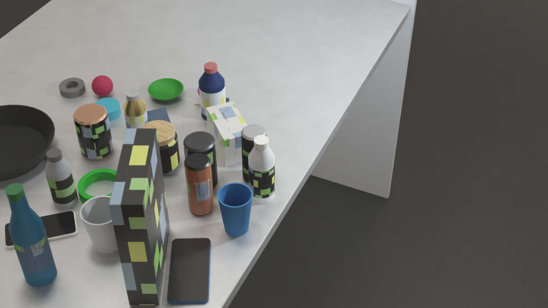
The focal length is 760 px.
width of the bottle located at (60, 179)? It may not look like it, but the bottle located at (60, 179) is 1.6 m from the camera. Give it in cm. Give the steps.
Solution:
Depth = 160.0 cm (as stated)
Endpoints: (47, 181), (72, 175)
Apparent size = √((72 - 47)² + (181 - 175)²) = 26 px
Physical size = depth · apparent size / focal length = 160.0 · 26 / 760 = 5.5 cm
